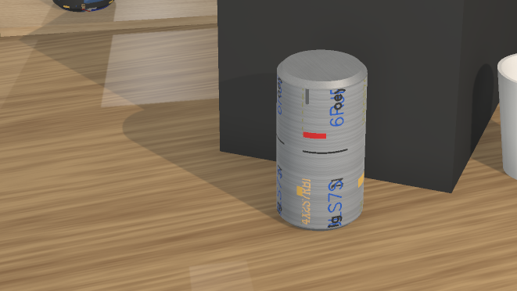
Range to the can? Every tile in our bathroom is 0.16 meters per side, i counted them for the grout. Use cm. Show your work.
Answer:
Physical size: about 6.4 cm
Edge pixels: (277, 140), (364, 140)
Size in the image = 364 - 277 = 87 px
Focal length: about 1190 px
Depth = focal length * physical size / size in the image = 1190 * 6.4 / 87 = 87.5 cm
